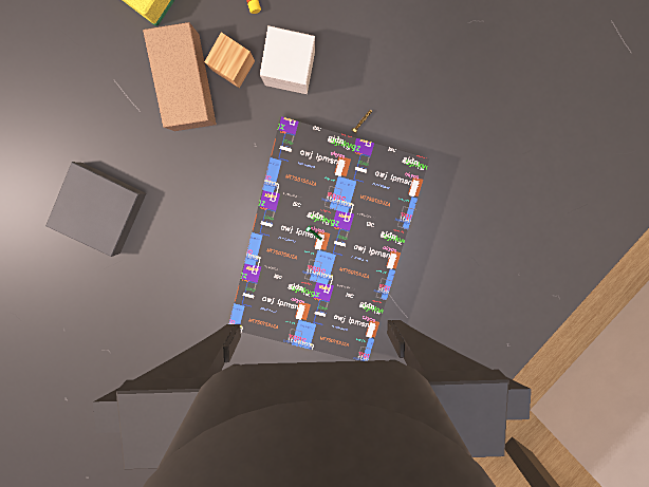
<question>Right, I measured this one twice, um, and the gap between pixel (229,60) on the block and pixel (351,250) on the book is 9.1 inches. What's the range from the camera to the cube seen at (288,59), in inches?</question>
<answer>15.6 inches.</answer>
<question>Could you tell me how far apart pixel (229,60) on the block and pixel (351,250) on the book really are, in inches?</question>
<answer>9.1 inches.</answer>
